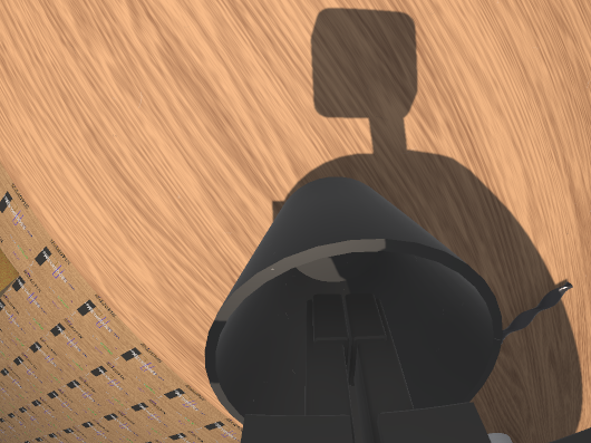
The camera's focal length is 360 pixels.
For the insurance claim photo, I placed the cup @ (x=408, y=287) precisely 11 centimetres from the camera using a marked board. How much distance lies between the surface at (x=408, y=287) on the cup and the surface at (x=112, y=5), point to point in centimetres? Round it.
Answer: 15 centimetres
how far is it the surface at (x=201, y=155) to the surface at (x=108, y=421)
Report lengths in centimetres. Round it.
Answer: 171 centimetres
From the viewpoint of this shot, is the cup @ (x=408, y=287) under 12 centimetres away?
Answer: yes
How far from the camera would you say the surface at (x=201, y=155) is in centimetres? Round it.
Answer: 12 centimetres
